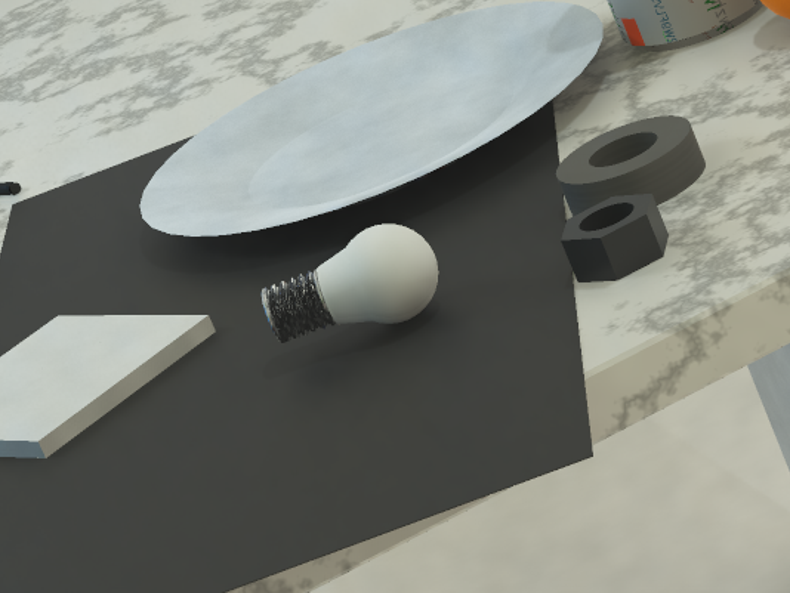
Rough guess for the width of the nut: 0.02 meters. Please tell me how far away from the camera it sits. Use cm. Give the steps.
Physical span: about 4.2 cm
Endpoints: (569, 257), (662, 219)
Span in the image = sqrt((662 - 569)^2 + (257 - 219)^2) = 100 px
Focal length: about 4370 px
Distance from the camera = focal length * physical span / span in the image = 4370 * 4.2 / 100 = 183.5 cm
